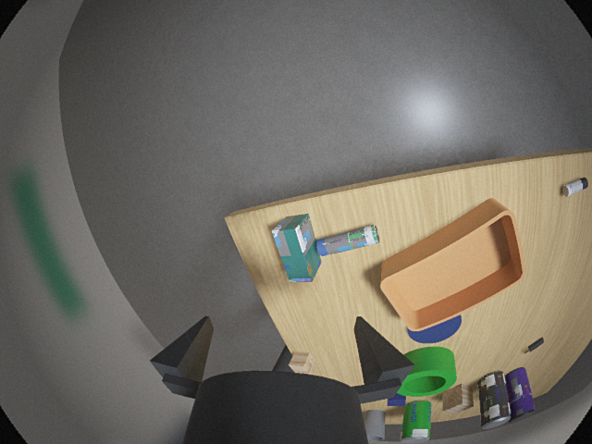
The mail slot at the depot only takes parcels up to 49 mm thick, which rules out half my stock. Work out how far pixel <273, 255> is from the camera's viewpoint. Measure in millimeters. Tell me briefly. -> The camera is separated from pixel <273, 255> by 301 mm.
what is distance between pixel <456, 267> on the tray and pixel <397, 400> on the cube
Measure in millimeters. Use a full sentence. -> The 3D distance between pixel <456, 267> on the tray and pixel <397, 400> on the cube comes to 331 mm.
